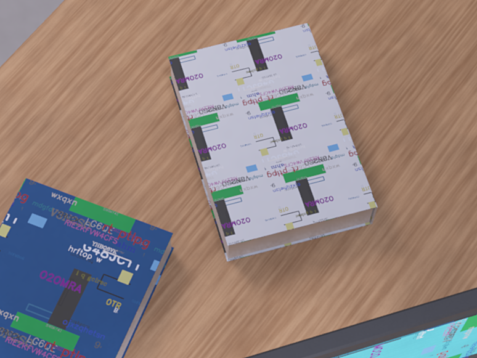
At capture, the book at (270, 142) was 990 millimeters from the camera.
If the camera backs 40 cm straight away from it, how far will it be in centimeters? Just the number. 139
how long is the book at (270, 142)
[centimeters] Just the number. 19
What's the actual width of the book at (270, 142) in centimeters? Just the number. 13
